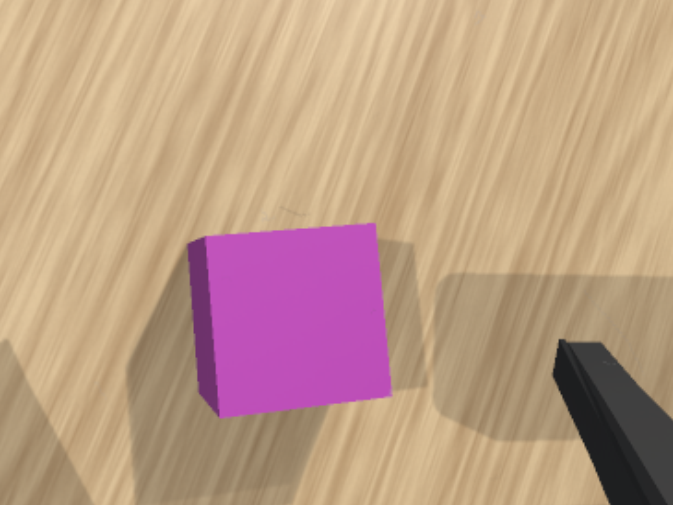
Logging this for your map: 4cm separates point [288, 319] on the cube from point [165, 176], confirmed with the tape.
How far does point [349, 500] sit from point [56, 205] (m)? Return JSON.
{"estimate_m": 0.075}
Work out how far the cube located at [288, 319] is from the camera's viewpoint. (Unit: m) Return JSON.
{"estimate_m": 0.121}
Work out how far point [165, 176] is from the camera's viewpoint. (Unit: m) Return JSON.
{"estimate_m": 0.143}
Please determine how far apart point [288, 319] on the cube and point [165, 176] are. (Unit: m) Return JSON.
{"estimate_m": 0.04}
